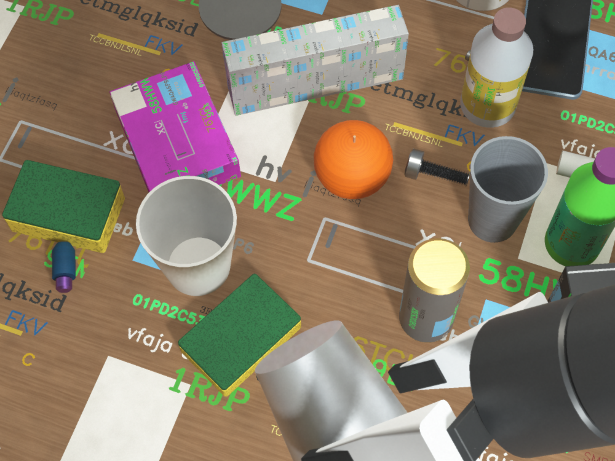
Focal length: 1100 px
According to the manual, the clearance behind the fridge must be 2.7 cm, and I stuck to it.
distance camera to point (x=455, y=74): 119 cm
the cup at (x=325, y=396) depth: 64 cm
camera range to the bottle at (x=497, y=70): 106 cm
